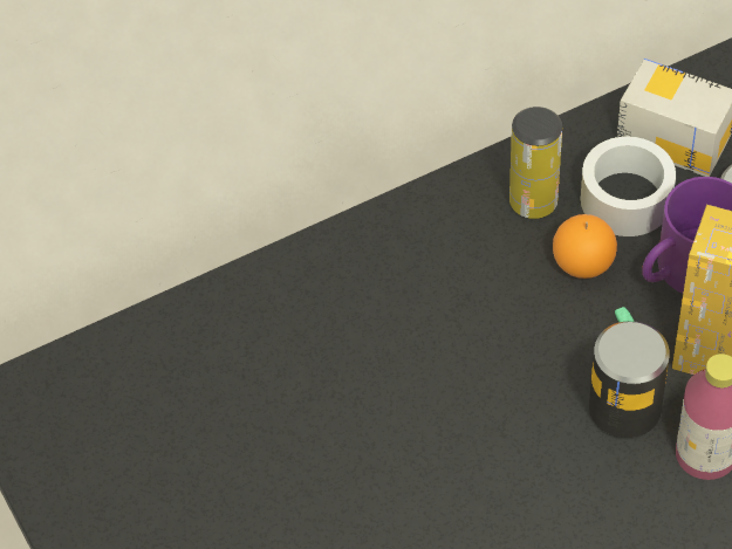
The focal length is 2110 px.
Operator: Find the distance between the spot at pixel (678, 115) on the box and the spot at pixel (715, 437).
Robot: approx. 41 cm
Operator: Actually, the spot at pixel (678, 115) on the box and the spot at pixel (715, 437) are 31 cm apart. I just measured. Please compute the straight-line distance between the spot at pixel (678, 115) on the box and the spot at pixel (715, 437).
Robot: 31 cm
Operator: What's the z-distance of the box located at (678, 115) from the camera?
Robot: approx. 172 cm
